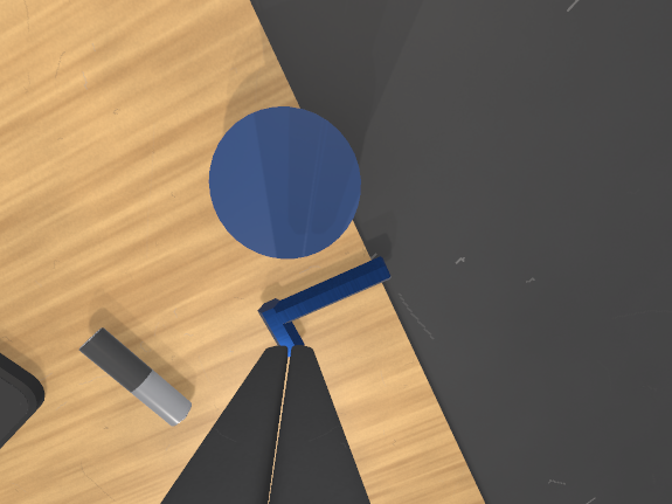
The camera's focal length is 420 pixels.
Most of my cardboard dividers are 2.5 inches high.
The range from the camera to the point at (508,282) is 6 inches.
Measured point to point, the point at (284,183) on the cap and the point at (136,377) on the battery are 3 inches apart.
